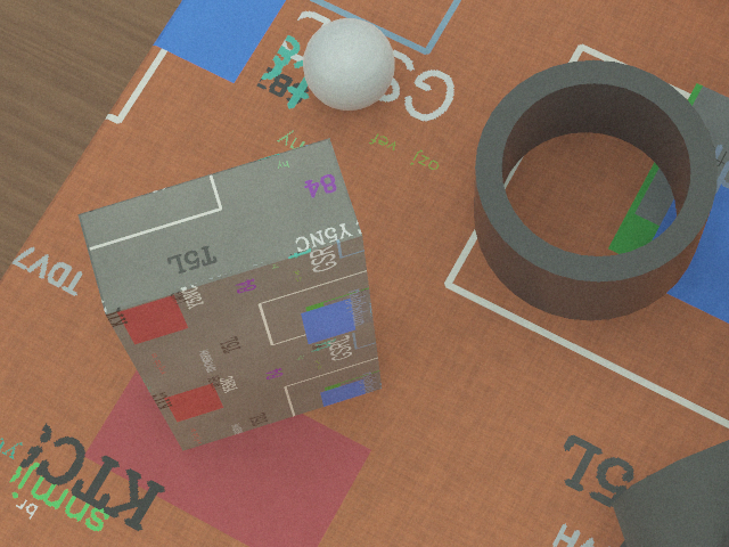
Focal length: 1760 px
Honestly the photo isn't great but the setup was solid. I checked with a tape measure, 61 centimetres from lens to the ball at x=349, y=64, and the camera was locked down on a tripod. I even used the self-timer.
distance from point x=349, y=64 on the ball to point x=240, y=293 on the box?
As the crow flies, point x=349, y=64 on the ball to point x=240, y=293 on the box is 15.6 centimetres.
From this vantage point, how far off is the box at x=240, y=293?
Relative to the camera, the box at x=240, y=293 sits at a depth of 47.8 centimetres.
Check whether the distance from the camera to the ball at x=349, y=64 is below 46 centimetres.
Nope.
